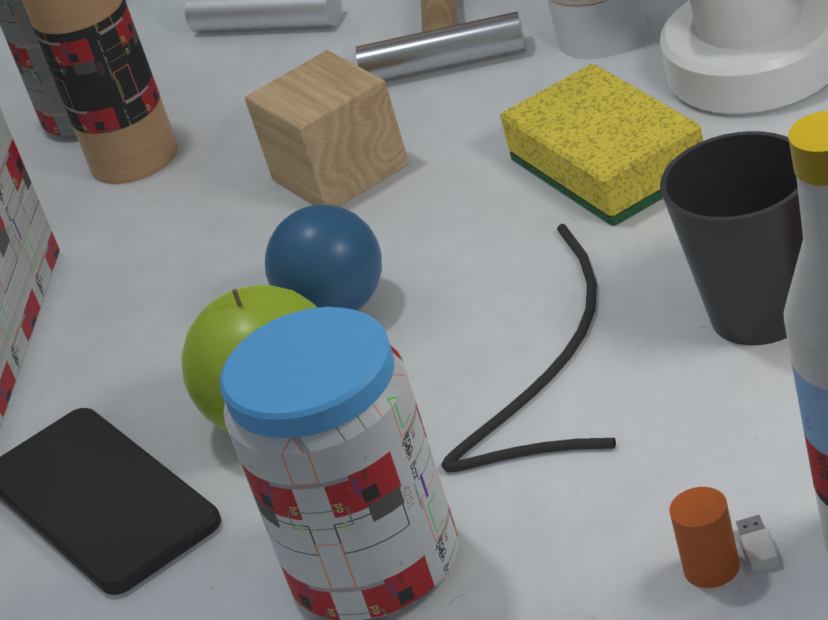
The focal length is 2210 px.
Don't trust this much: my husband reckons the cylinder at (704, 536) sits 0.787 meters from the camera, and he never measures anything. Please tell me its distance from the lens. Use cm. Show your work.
Real size: about 2.6 cm
Endpoints: (677, 543), (732, 531)
Size in pixels = sqrt((732 - 677)^2 + (543 - 531)^2) = 56 px
Distance from the camera = focal length * real size / size in pixels = 2210 * 2.6 / 56 = 102.6 cm
